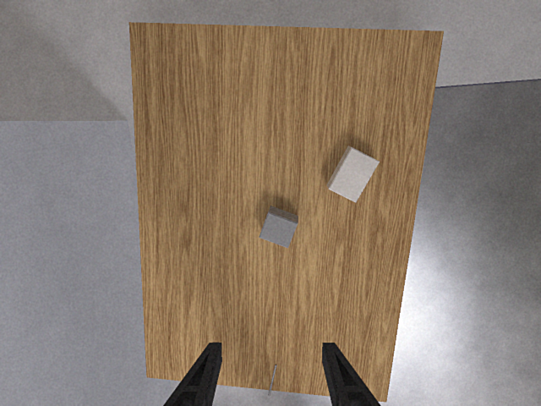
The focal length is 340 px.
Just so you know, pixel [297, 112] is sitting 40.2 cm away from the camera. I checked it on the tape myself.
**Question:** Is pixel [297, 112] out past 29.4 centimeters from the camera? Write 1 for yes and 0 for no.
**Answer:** 1

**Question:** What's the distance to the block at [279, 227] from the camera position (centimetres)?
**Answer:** 40.2

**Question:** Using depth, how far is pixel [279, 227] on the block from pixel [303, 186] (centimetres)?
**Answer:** 6.1

